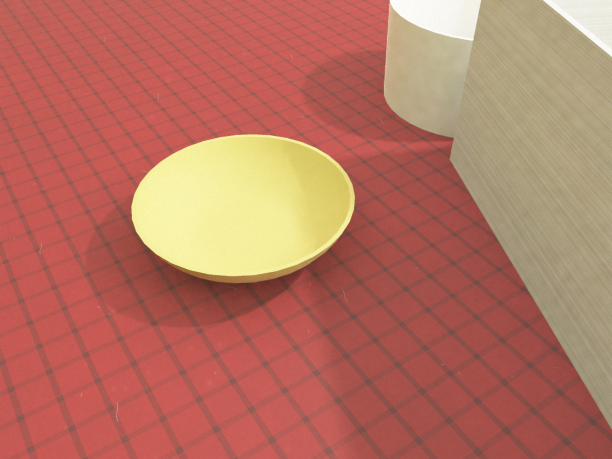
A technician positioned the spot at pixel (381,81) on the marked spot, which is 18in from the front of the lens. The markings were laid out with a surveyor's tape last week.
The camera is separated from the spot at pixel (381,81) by 18in.
